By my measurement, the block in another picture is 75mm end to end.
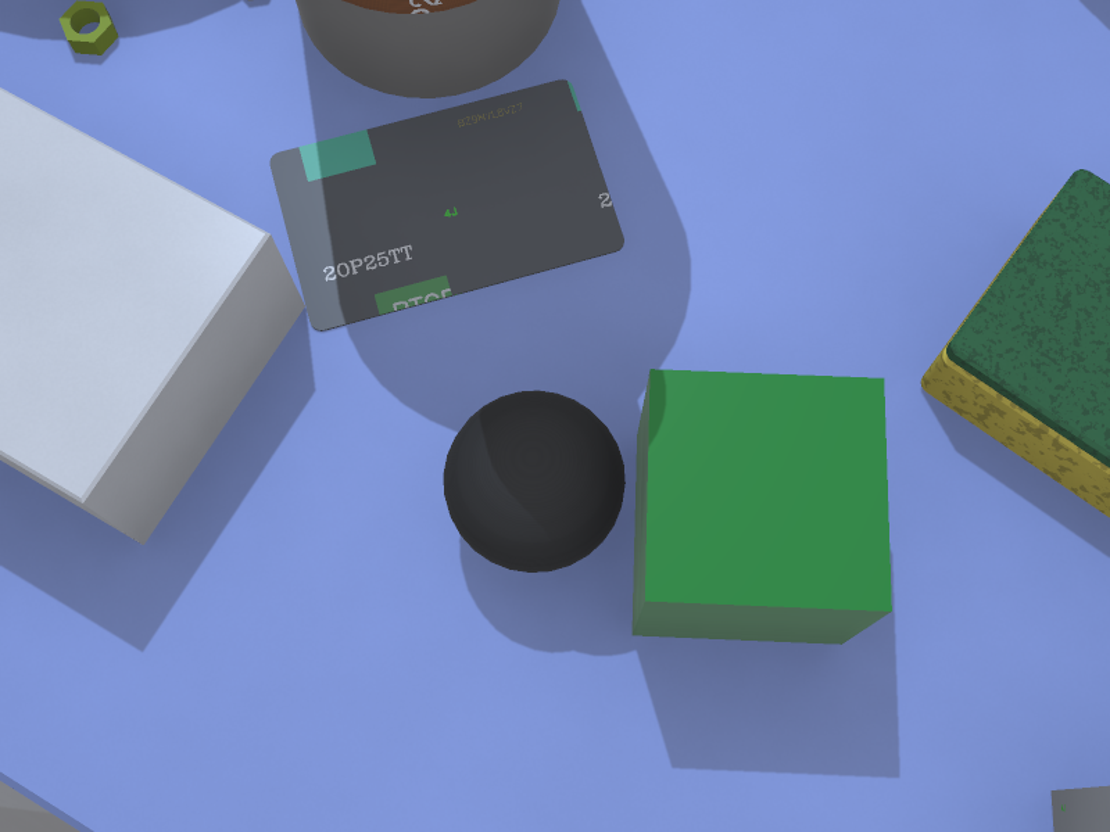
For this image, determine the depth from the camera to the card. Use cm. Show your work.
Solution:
Real size ≈ 8.6 cm
Opposite edges: (290, 244), (597, 161)
Size in the image = √((597 − 290)² + (244 − 161)²) = 318 px
Focal length ≈ 1330 px
Distance from the camera = focal length × real size / size in the image = 1330 × 8.6 / 318 = 36.0 cm
